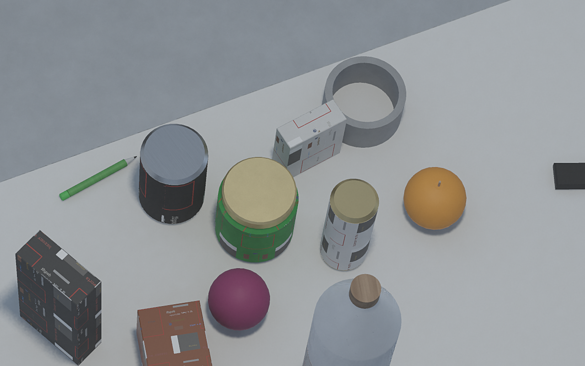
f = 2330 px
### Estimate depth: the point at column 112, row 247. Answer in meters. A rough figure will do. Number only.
2.6

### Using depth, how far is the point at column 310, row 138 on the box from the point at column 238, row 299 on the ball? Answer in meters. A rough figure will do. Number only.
0.2

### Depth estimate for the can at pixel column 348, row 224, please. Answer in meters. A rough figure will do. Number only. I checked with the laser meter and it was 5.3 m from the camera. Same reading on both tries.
5.3

